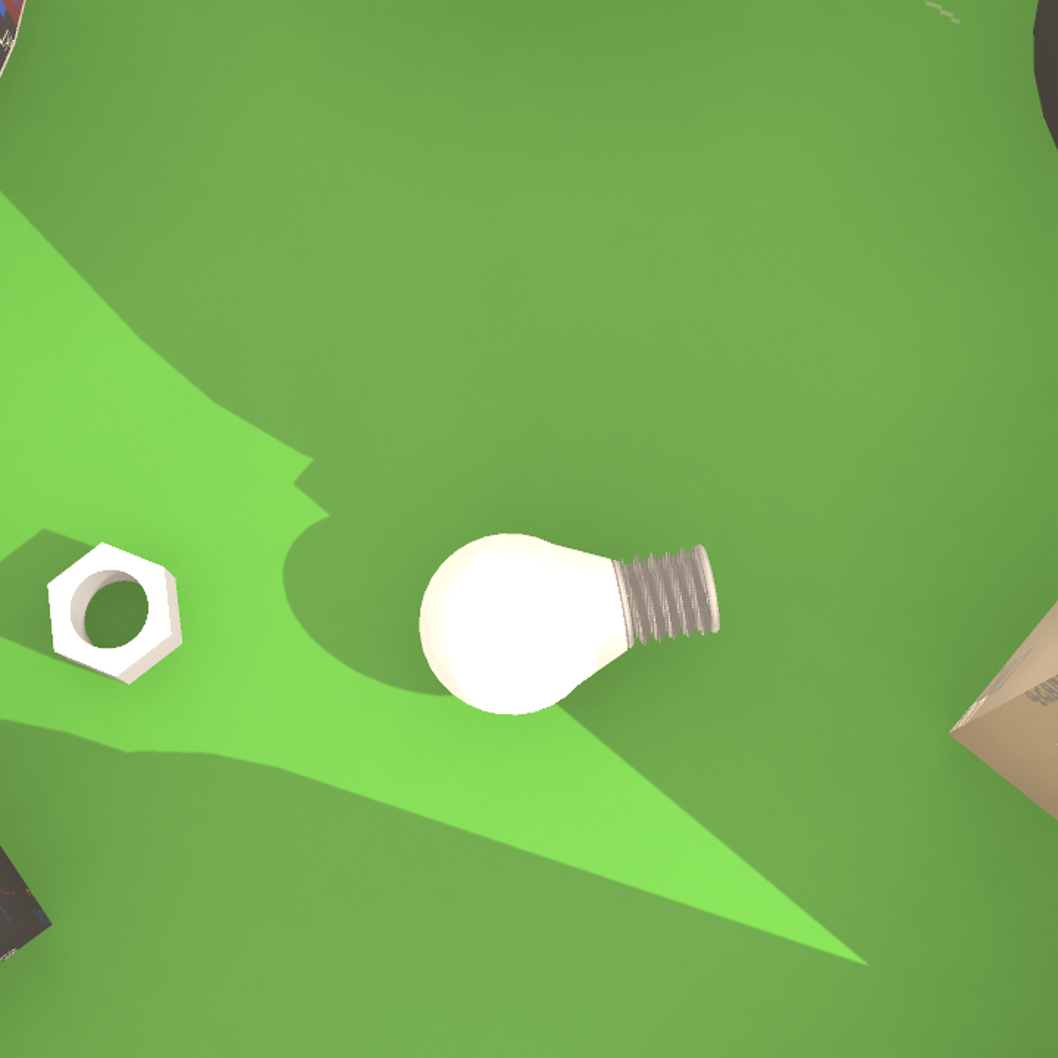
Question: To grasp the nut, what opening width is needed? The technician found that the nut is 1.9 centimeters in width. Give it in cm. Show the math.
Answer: True size ≈ 1.9 cm (as stated)
So the width is 1.9 cm.
